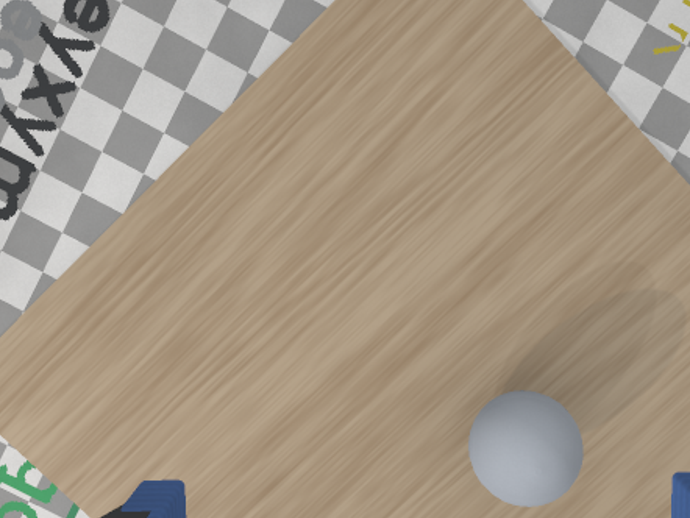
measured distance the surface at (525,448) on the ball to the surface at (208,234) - 13.4 centimeters
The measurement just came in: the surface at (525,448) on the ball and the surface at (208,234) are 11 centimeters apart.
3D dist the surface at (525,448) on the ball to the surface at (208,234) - 11 centimeters
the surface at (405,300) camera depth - 21.9 centimeters
